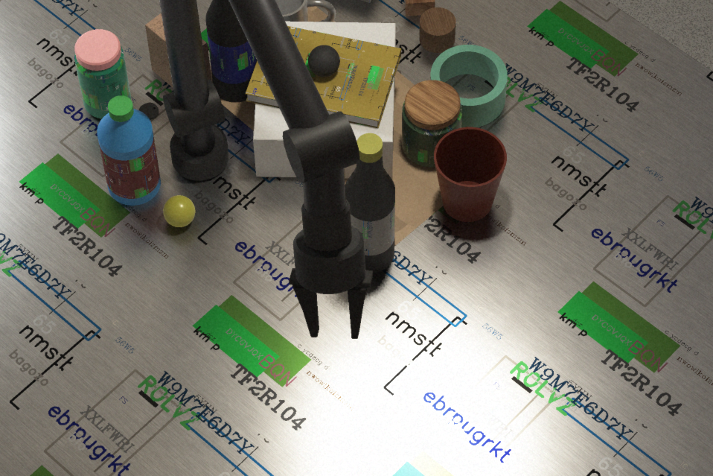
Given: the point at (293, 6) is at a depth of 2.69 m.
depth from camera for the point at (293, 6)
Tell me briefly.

That's 2.69 m.

